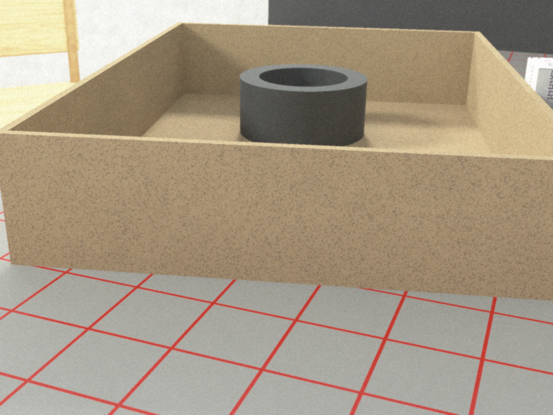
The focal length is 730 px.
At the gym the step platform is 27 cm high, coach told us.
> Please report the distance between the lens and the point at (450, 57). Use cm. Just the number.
72
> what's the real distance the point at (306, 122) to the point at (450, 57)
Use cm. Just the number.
22
